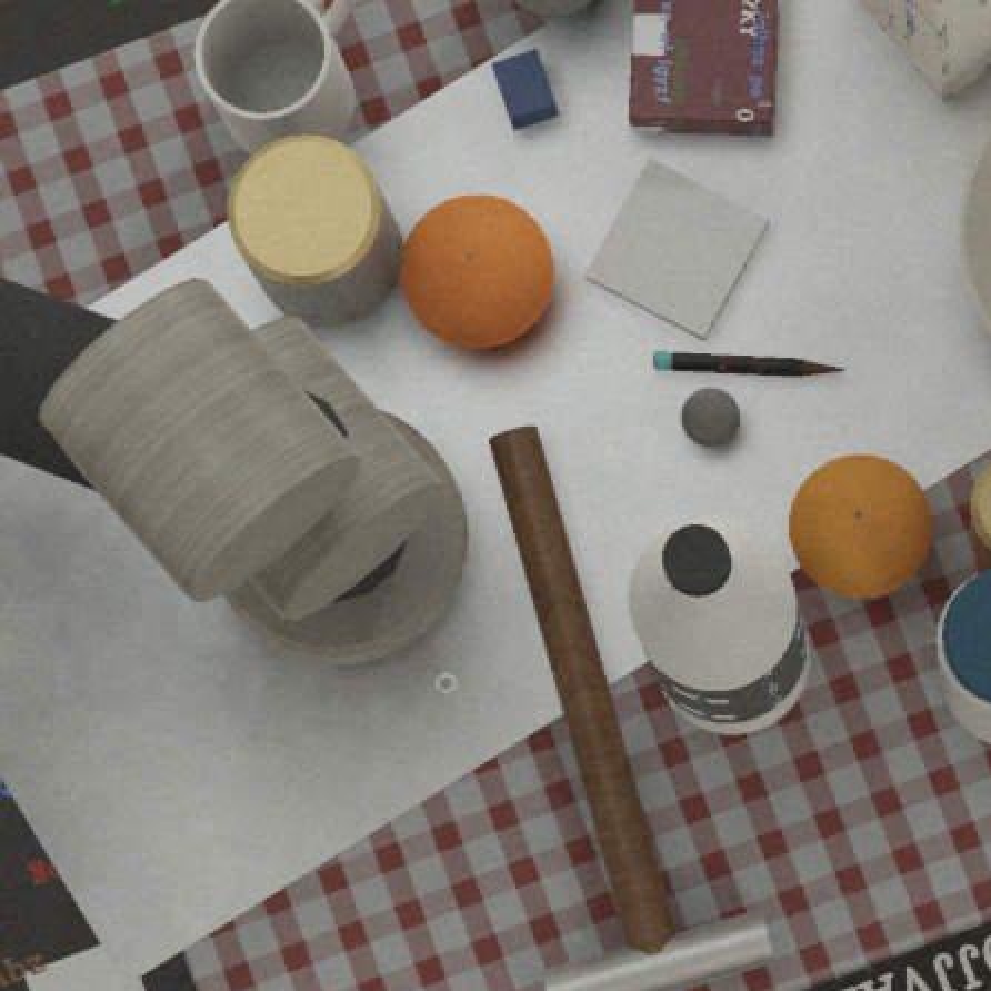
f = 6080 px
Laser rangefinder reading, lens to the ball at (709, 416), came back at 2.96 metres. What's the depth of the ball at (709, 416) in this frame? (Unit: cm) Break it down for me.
Depth = 296.0 cm (from the question)
There's nothing to calculate: the depth is 296.0 cm.
